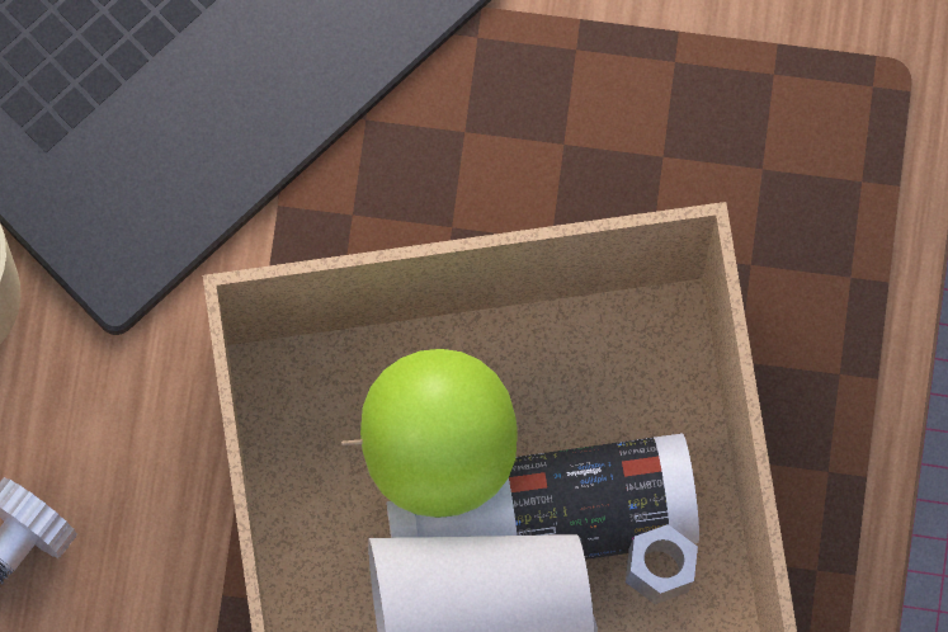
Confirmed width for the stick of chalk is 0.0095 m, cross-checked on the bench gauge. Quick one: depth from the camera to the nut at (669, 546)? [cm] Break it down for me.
True size ≈ 3.6 cm
Edge pixels: (632, 542), (690, 586)
Size in pixels = sqrt((690 - 632)^2 + (586 - 542)^2) = 73 px
Focal length ≈ 4380 px
Distance from the camera = focal length * true size / size in pixels = 4380 * 3.6 / 73 = 216.0 cm
